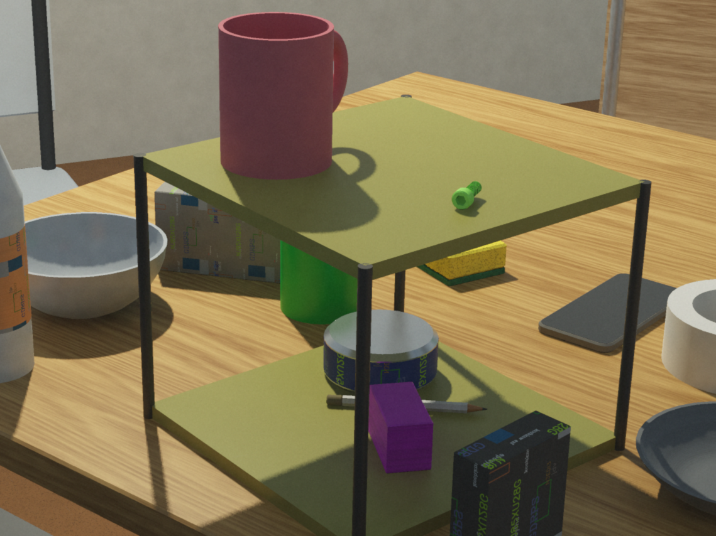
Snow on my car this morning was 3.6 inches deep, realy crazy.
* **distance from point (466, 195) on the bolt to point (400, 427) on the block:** 6.6 inches
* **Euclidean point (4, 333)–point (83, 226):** 8.3 inches
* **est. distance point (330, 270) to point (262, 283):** 4.3 inches
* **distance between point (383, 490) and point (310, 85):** 10.5 inches
